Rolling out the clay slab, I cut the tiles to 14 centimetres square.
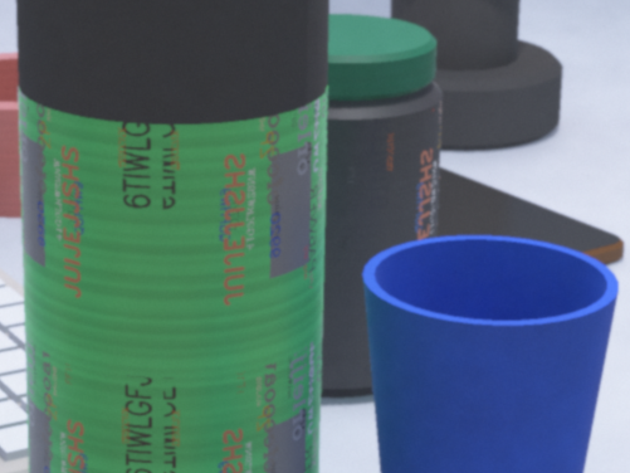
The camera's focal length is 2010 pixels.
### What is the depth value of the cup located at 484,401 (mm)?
Roughly 511 mm from the viewpoint.

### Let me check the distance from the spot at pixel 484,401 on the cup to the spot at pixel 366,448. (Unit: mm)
My estimate is 144 mm.

